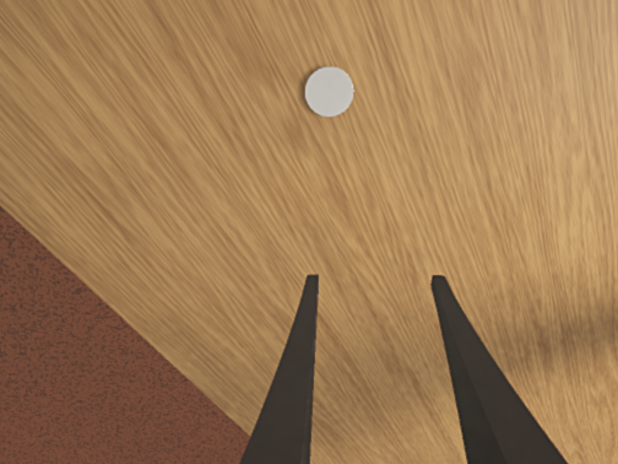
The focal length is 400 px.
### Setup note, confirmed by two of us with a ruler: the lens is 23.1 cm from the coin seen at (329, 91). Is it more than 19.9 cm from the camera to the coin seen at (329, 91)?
Yes.

